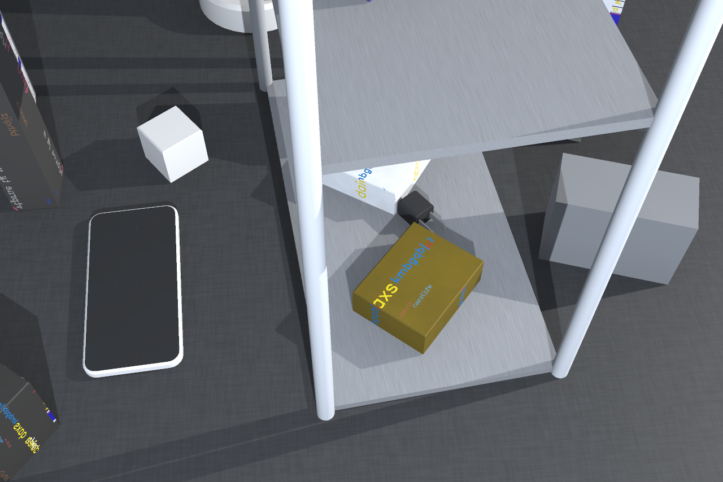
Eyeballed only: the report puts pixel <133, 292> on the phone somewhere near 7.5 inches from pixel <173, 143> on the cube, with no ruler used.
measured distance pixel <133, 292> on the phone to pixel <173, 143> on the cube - 5.4 inches
